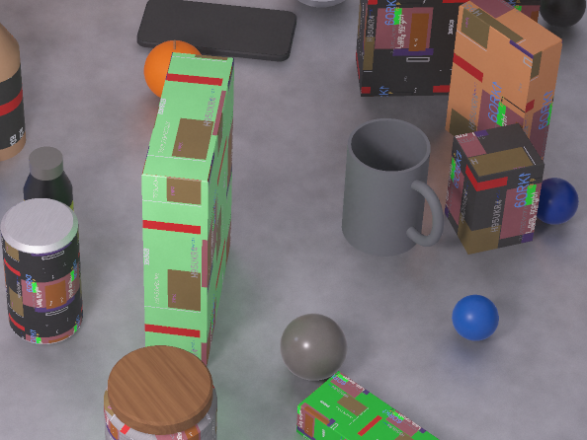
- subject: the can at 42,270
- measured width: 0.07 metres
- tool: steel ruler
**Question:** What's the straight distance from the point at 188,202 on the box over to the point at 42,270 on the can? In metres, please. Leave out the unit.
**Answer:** 0.18

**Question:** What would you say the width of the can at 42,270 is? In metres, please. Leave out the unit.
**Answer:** 0.07

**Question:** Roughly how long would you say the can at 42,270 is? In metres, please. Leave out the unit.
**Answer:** 0.14

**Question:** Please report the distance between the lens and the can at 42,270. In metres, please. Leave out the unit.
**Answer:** 1.84

